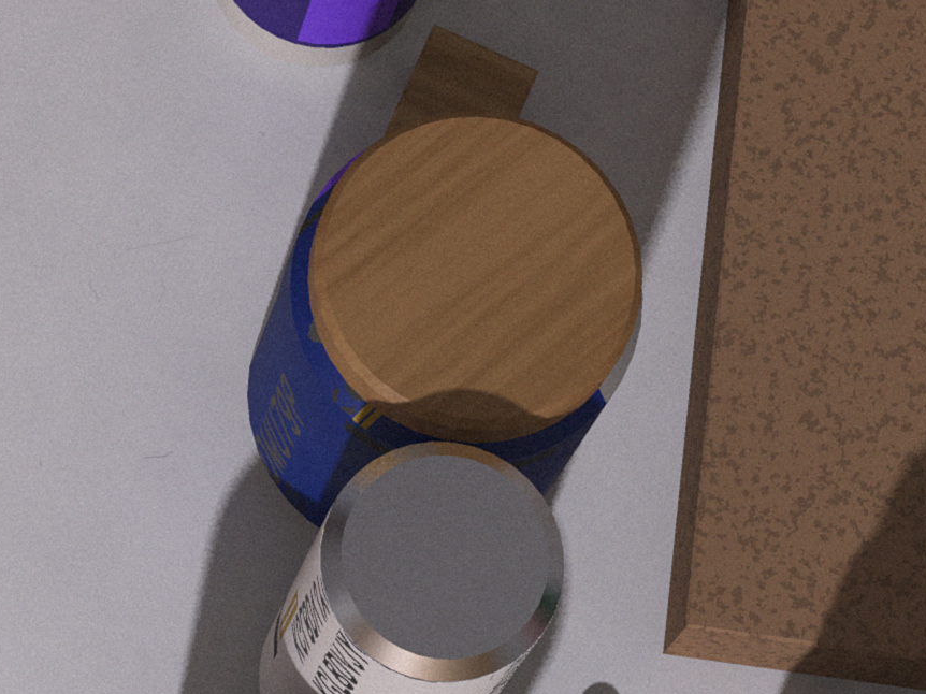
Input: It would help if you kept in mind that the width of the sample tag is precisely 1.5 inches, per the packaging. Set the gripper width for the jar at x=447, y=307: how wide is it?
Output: ~2.8 inches
